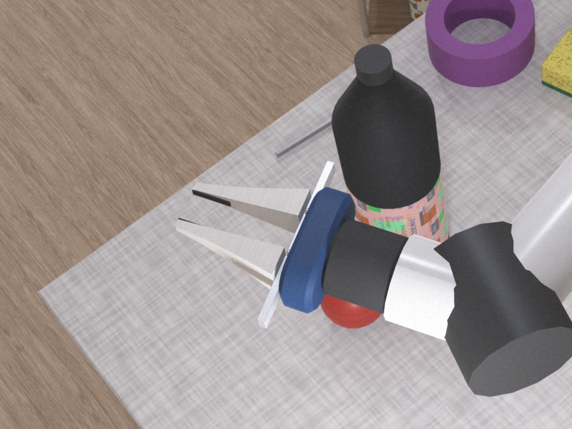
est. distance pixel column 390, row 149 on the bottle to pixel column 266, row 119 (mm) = 1496
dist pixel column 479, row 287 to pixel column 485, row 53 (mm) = 549
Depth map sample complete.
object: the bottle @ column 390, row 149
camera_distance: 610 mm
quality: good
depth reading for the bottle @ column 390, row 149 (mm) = 610
